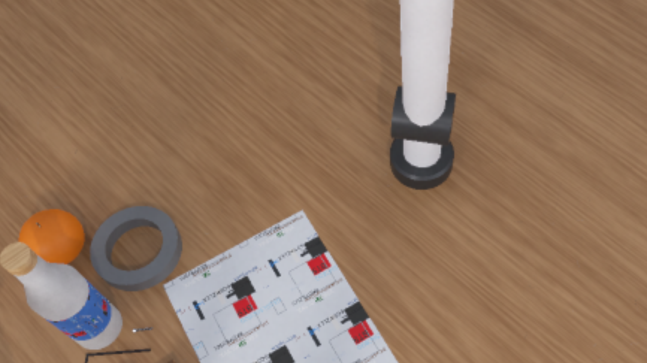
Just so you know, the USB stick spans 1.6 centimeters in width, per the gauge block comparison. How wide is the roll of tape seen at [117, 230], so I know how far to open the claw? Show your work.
Distance: about 94.6 cm
Endpoints: (105, 280), (168, 216)
Size in the image = sqrt((168 - 105)^2 + (280 - 216)^2) = 90 px
Focal length: about 710 px
Real size = distance * size in the image / focal length = 94.6 * 90 / 710 = 12.0 cm
